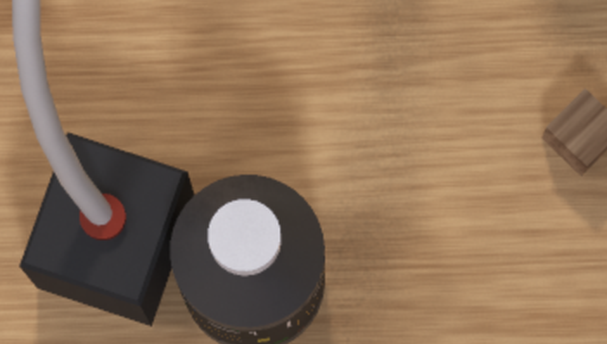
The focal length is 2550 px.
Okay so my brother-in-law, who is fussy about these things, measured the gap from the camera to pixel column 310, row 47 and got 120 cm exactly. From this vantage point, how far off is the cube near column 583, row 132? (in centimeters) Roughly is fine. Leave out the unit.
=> 117
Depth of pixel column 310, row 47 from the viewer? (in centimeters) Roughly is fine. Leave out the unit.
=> 120
